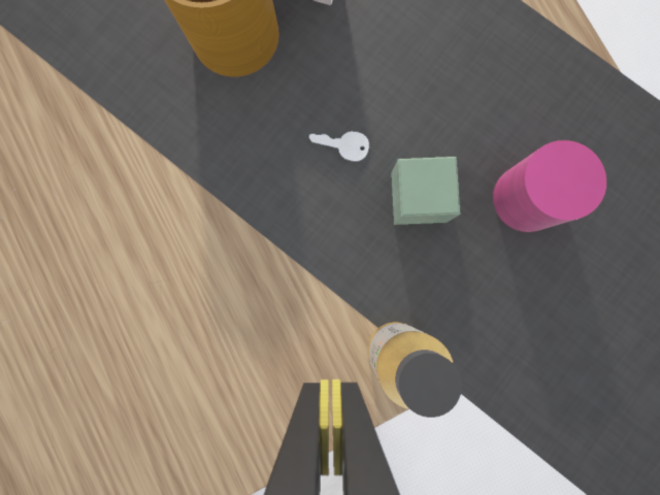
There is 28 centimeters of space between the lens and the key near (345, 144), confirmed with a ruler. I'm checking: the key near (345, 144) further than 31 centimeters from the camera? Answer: no
